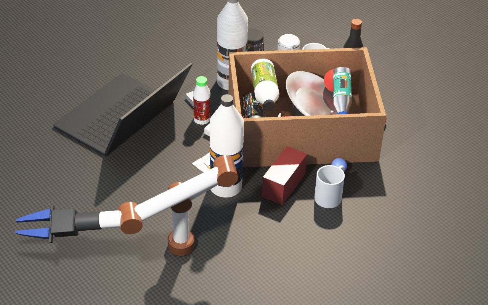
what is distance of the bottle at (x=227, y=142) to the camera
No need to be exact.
approximately 9 feet
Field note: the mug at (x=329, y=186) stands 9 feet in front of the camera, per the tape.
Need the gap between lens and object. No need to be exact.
9 feet
